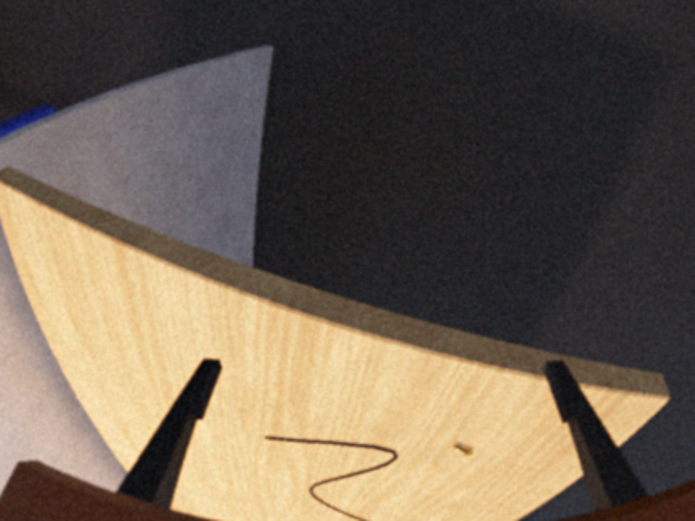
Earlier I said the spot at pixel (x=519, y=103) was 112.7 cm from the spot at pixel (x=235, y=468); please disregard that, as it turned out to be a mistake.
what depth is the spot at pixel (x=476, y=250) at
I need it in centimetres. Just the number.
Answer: 116
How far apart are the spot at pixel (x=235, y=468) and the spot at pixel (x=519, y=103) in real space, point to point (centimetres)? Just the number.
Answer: 97.7
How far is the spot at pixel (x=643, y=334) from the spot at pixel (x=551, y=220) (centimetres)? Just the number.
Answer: 65.7
